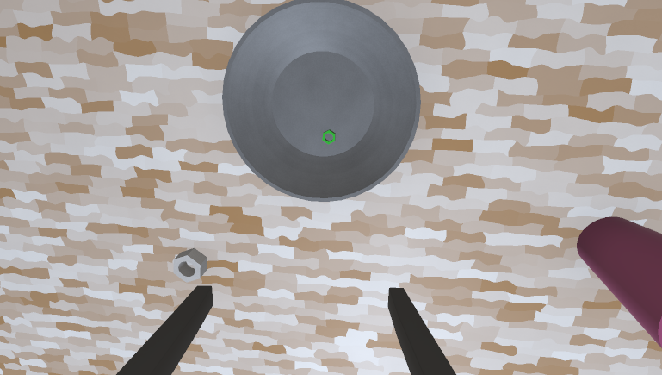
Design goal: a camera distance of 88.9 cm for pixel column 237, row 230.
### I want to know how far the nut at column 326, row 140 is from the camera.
roughly 25.6 cm

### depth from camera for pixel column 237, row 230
roughly 30.1 cm

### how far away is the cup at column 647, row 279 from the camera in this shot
roughly 20 cm

